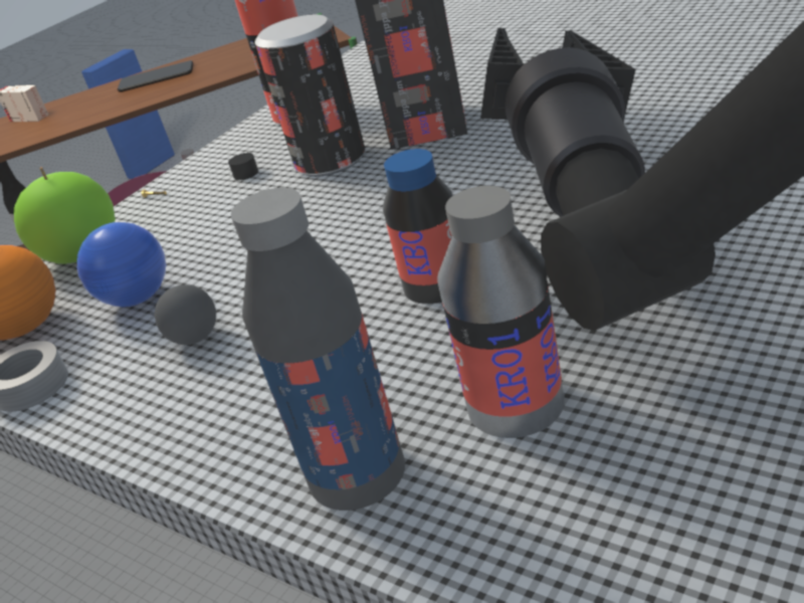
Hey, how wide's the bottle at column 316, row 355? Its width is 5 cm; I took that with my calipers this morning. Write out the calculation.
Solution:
Real size: about 5.0 cm (from the question)
No estimate is needed, so the answer is 5.0 cm.
